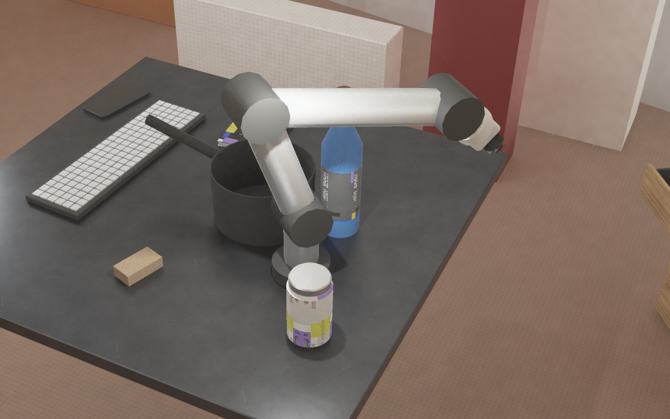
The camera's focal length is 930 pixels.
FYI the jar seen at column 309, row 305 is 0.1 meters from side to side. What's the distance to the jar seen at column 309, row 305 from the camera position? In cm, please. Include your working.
Physical size ≈ 10.0 cm (your figure)
Edge pixels: (287, 305), (332, 305)
Apparent size = 332 − 287 = 45 px
Depth = focal length × physical size ÷ apparent size = 930 × 10.0 ÷ 45 = 206.7 cm
